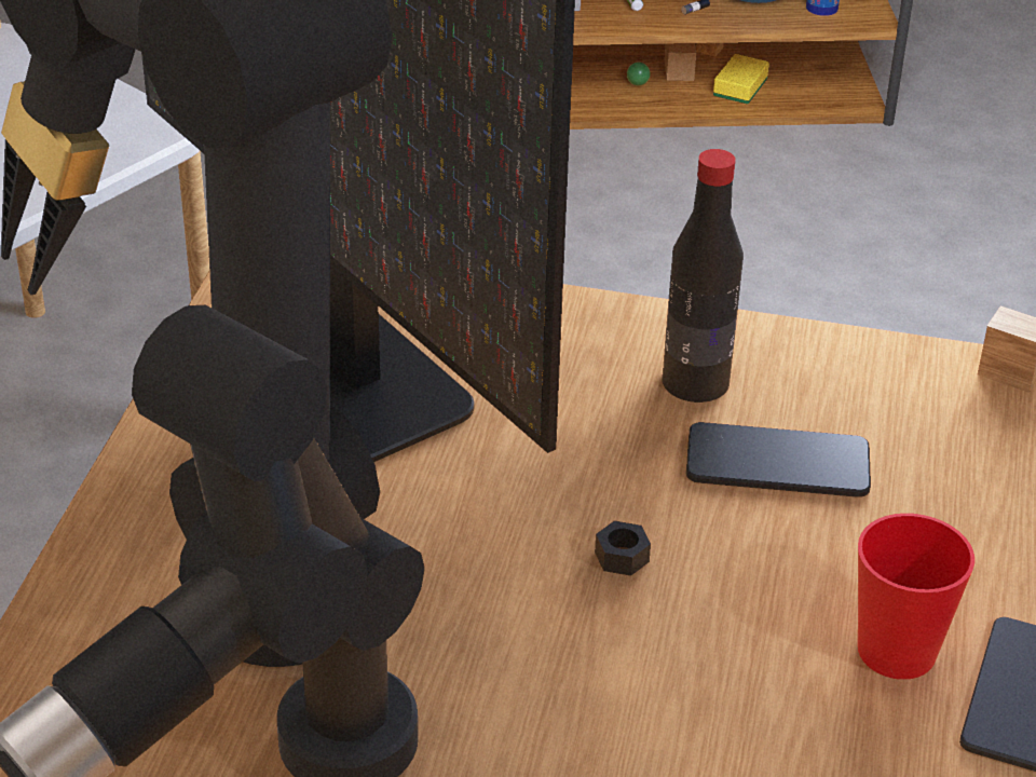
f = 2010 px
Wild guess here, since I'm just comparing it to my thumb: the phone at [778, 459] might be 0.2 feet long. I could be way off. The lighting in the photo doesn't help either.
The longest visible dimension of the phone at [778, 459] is 0.5 feet.
